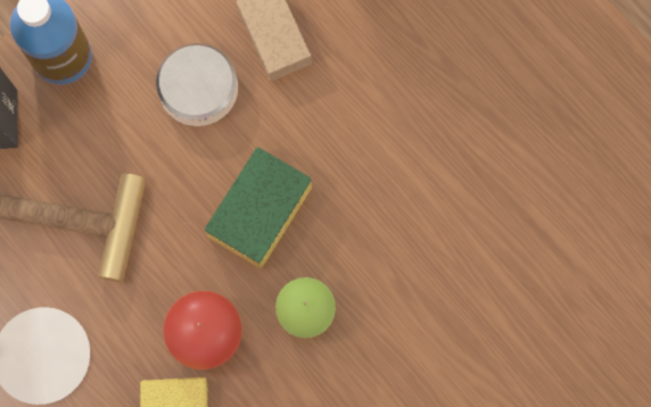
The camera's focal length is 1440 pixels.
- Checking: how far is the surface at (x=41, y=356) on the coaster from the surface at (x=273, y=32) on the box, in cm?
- about 41 centimeters
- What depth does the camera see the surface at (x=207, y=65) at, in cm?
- about 153 centimeters
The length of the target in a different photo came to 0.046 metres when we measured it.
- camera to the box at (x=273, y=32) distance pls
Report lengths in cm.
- about 154 centimeters
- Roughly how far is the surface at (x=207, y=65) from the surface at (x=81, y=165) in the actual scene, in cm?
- about 17 centimeters
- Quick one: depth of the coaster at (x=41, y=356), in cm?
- about 150 centimeters
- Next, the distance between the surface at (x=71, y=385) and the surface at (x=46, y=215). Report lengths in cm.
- about 18 centimeters
